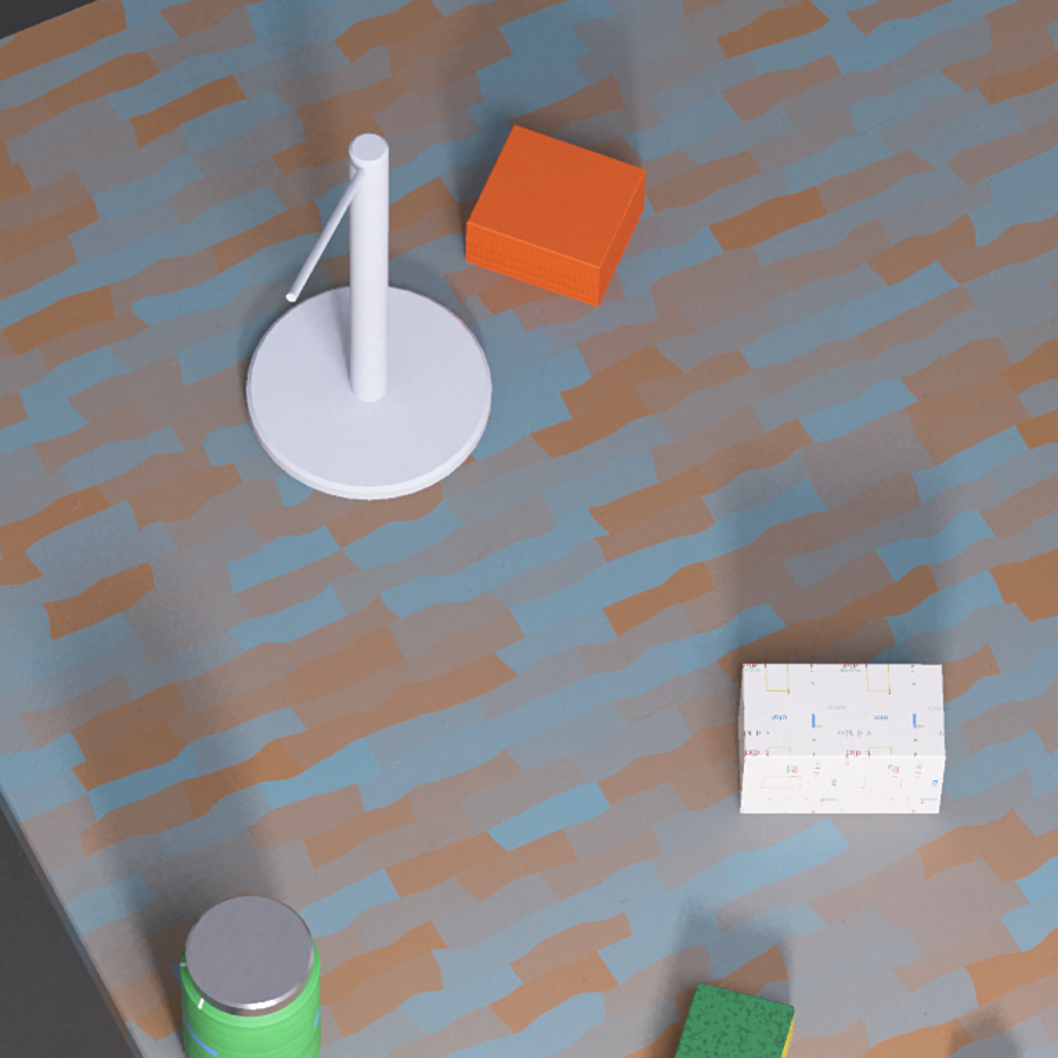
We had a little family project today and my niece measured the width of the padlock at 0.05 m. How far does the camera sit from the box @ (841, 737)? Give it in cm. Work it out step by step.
Physical size ≈ 12.8 cm
Edges: (739, 738), (943, 738)
Size in the image = 943 - 739 = 204 px
Focal length ≈ 8180 px
Depth = focal length × physical size / size in the image = 8180 × 12.8 / 204 = 513.3 cm
